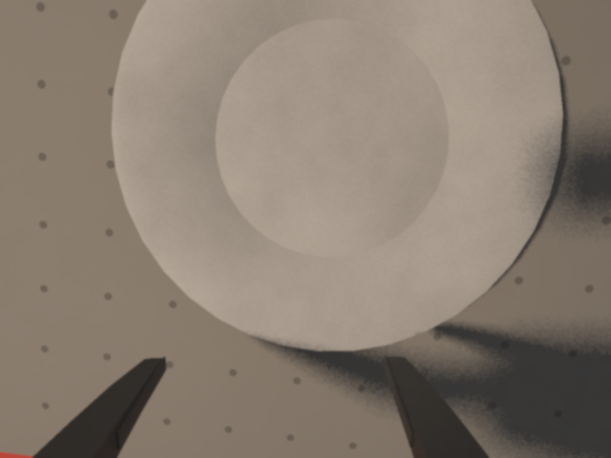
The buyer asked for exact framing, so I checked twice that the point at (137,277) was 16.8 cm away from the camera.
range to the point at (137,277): 16.8 cm
